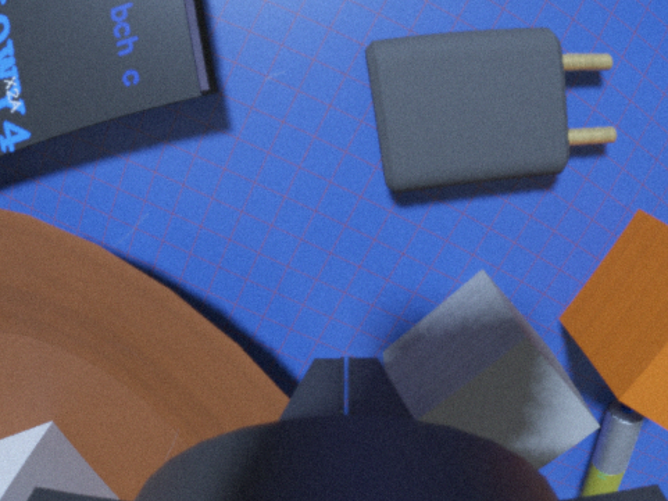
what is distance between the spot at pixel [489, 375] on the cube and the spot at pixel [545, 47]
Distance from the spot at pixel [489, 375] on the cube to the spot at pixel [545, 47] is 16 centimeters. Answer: 16 centimeters
